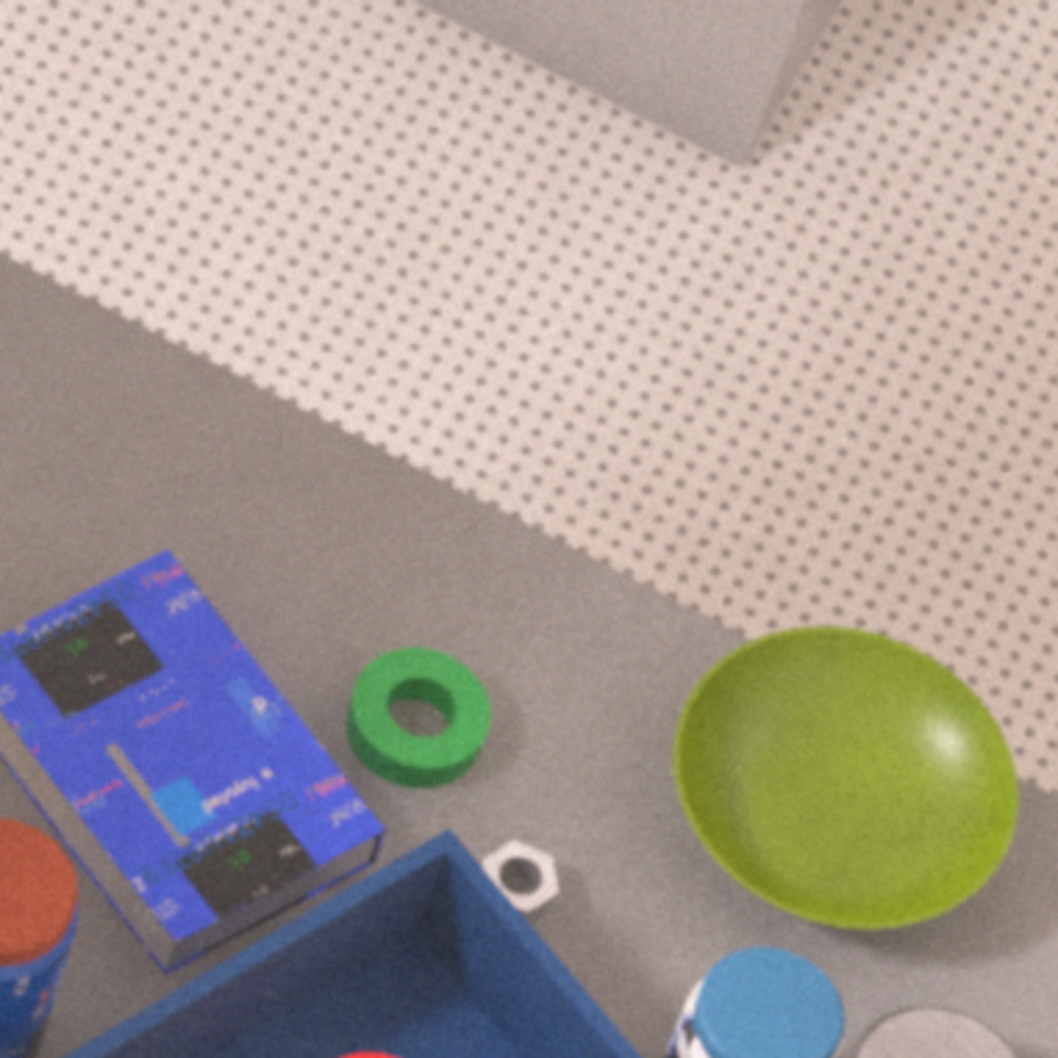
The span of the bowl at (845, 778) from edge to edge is 0.5 feet.
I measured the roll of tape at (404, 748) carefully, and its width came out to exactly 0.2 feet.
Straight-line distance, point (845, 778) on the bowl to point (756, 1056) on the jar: 0.7 feet.
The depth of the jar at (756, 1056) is 12.2 feet.
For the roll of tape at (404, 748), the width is 0.2 feet.
